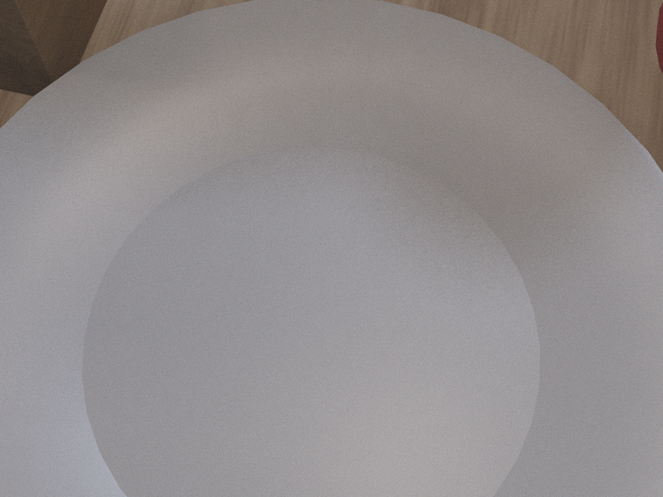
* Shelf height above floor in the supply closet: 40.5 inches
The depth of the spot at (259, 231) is 10.7 inches.
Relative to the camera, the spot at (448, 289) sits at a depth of 10.3 inches.
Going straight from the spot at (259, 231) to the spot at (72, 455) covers 3.2 inches.
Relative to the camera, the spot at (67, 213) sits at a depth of 10.5 inches.
